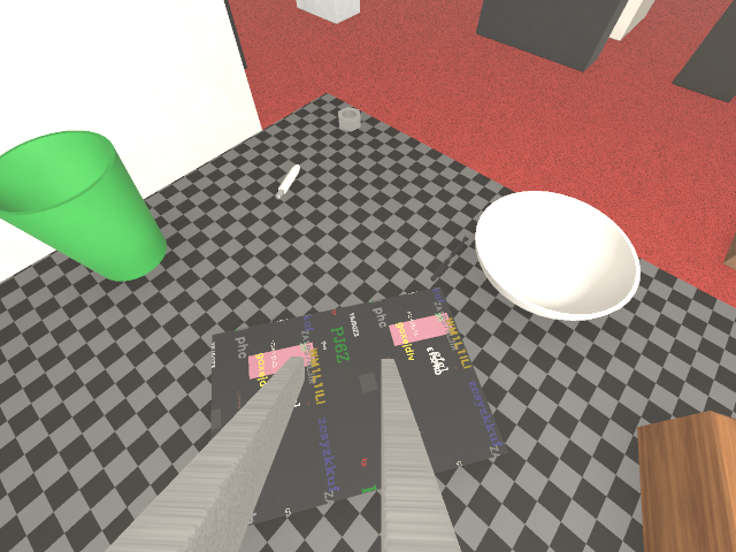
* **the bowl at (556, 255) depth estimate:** 304 mm.
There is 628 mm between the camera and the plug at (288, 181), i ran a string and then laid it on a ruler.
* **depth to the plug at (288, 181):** 628 mm.
